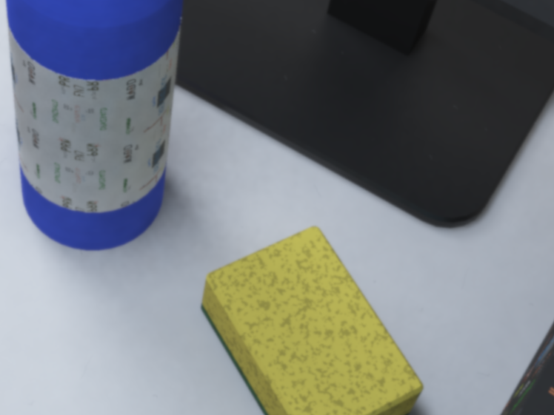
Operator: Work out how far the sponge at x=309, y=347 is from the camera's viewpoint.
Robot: 24.1 inches
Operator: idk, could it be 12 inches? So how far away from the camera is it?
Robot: 24.1 inches
